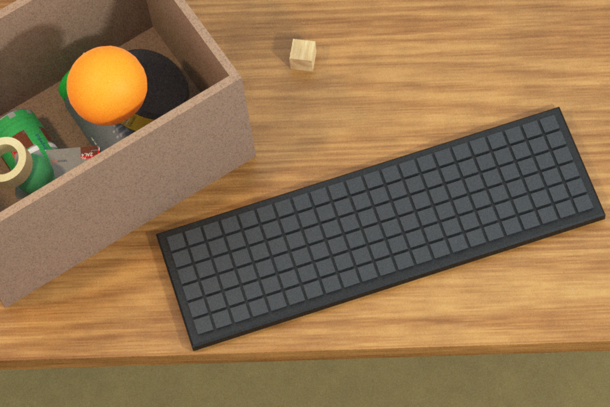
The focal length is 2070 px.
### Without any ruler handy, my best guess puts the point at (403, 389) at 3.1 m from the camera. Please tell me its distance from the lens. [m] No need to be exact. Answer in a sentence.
The distance between the lens and the point at (403, 389) is 2.7 m.

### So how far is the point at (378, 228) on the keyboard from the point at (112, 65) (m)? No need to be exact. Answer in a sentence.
The 3D distance between the point at (378, 228) on the keyboard and the point at (112, 65) comes to 0.3 m.

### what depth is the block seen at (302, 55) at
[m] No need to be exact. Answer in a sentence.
Along the camera's viewing axis, the block seen at (302, 55) is 2.2 m out.

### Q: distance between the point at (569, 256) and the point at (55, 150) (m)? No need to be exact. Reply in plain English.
Straight-line distance, the point at (569, 256) to the point at (55, 150): 0.5 m.

